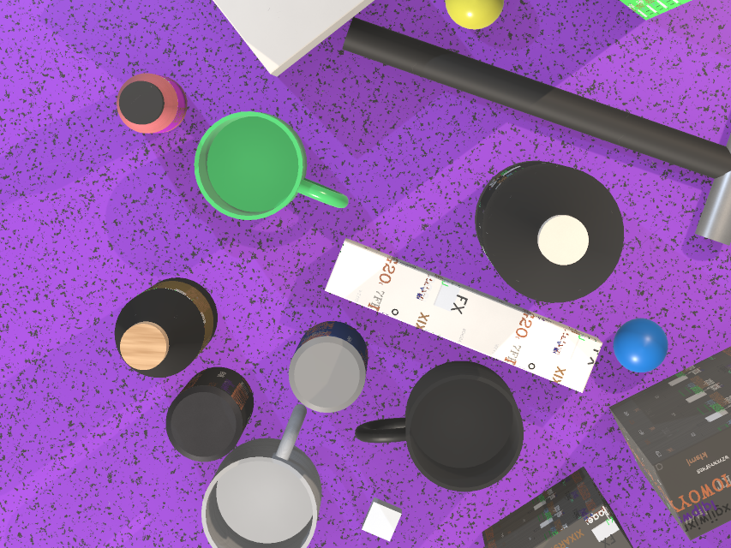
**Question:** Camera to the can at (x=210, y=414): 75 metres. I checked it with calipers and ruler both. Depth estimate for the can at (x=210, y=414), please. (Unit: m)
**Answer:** It looks closer to 1.6 metres, so I'd double-check that 75 metres.

